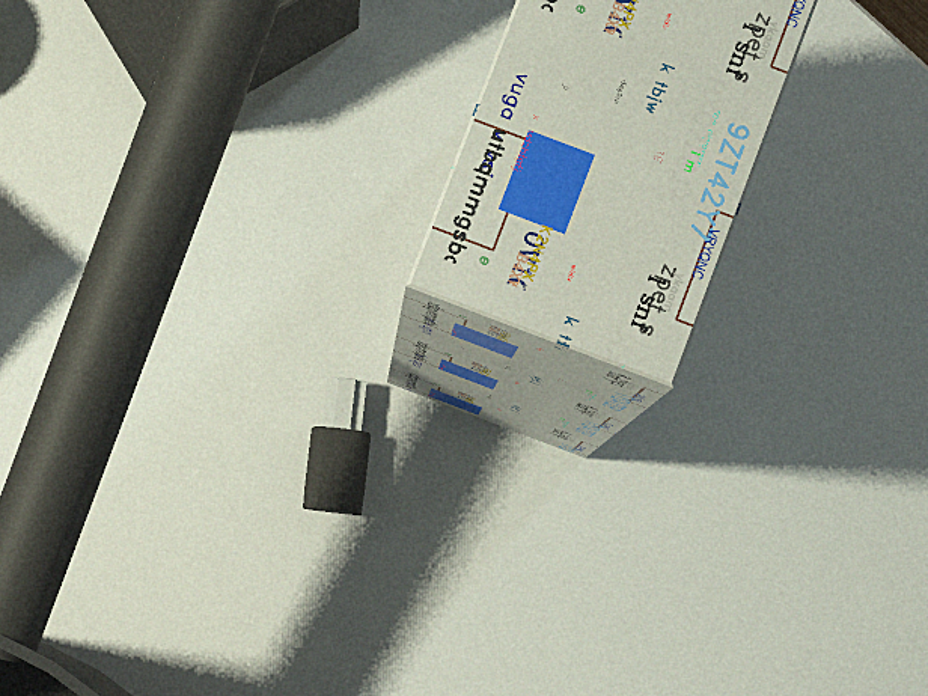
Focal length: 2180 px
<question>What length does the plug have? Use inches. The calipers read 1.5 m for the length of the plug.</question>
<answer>I think there's been a mix-up: it looks like 1.5 in, not 1.5 m.</answer>
